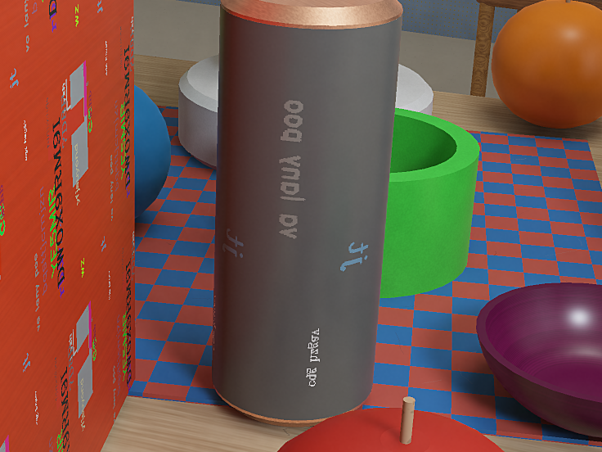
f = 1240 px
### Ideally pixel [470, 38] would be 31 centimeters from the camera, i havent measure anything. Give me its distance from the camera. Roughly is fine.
Roughly 371 centimeters

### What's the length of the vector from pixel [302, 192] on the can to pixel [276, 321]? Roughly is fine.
Roughly 4 centimeters

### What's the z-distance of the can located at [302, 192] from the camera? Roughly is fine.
Roughly 35 centimeters

